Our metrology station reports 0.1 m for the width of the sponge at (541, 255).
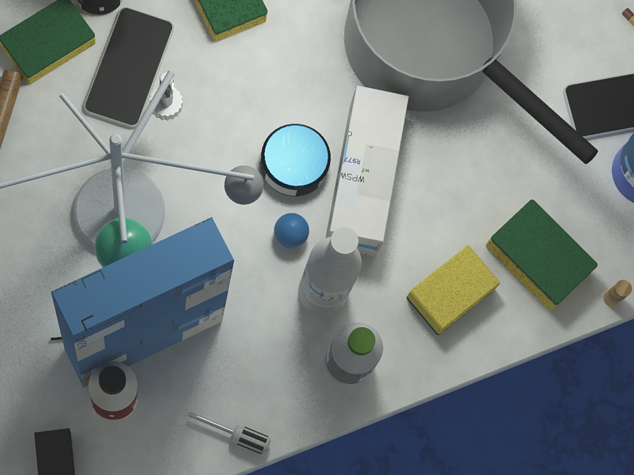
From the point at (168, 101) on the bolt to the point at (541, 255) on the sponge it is 0.43 m.
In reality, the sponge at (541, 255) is 0.1 m wide.
